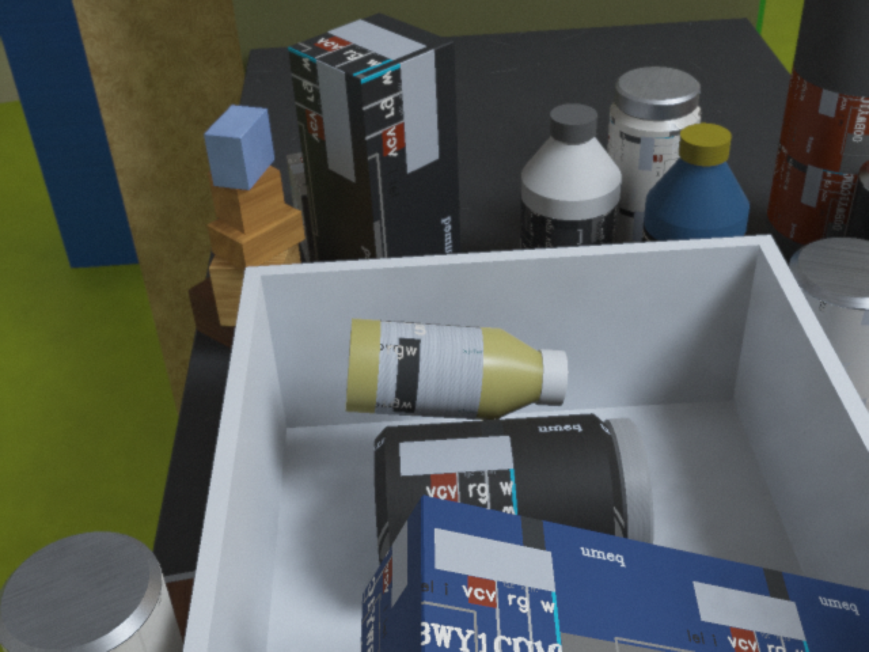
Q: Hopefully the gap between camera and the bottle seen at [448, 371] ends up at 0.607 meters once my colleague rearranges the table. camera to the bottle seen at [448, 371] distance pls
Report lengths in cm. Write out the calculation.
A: Physical size ≈ 4.7 cm
Endpoints: (454, 417), (460, 326)
Size in the image = sqrt((460 - 454)^2 + (417 - 326)^2) = 91 px
Focal length ≈ 1070 px
Depth = focal length * physical size / size in the image = 1070 * 4.7 / 91 = 55.3 cm
